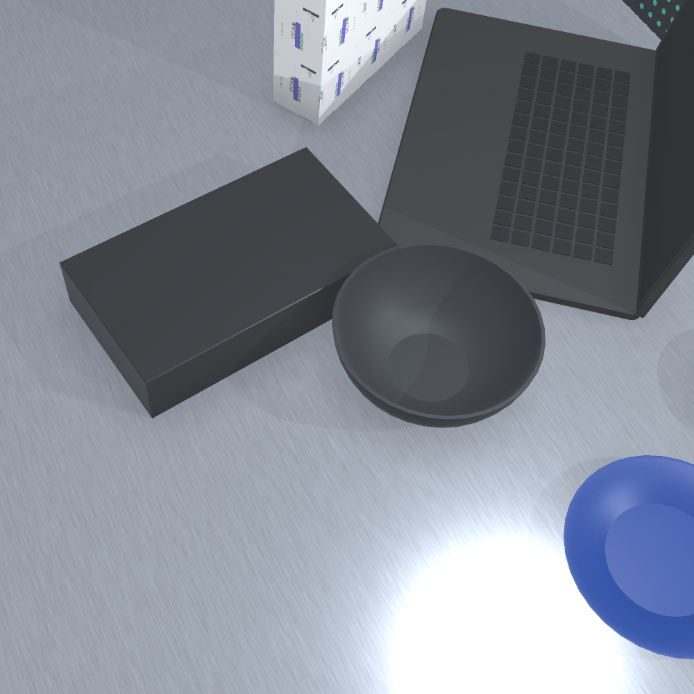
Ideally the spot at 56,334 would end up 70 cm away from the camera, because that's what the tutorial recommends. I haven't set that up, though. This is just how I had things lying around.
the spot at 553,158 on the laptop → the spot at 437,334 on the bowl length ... 24 cm
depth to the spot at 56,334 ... 83 cm
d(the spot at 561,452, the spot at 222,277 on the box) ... 31 cm
